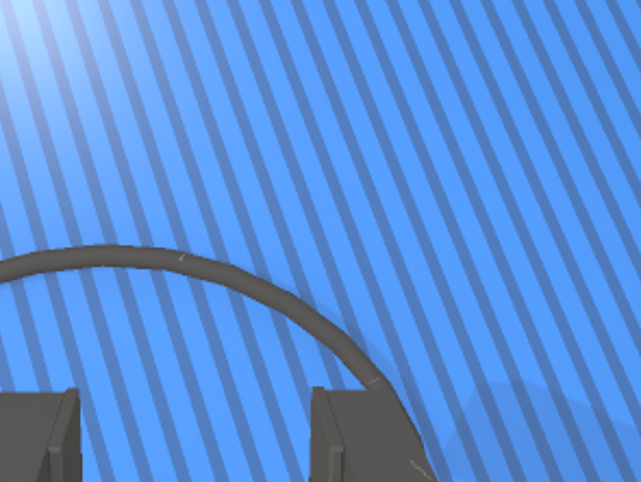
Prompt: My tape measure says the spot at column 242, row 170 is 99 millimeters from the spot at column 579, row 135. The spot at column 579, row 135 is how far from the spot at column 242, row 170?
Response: 99 millimeters.

